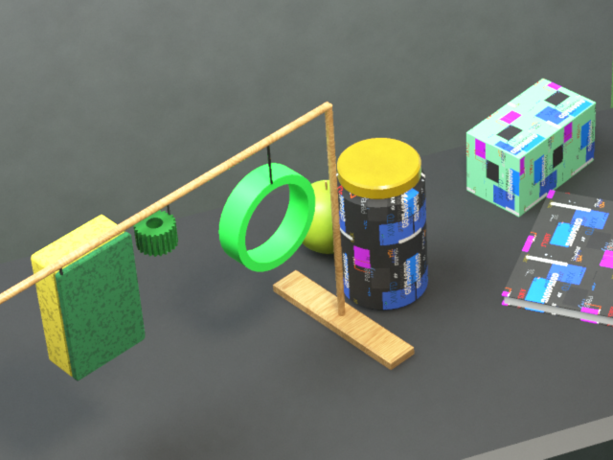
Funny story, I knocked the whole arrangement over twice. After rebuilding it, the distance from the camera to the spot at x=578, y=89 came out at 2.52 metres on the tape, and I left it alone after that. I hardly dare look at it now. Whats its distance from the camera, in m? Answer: That's 2.52 metres.
